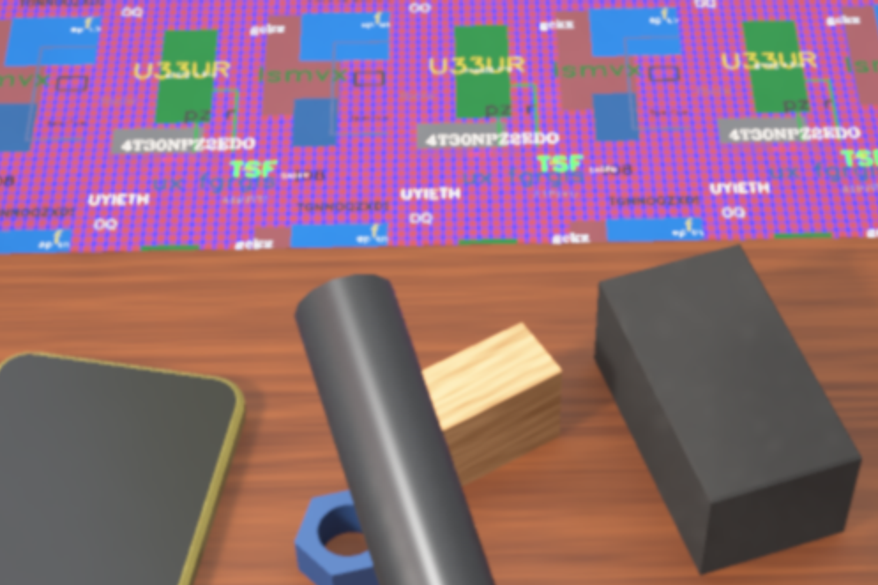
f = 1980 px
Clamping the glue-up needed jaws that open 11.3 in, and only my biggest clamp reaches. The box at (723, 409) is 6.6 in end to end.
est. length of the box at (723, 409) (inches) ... 6.6
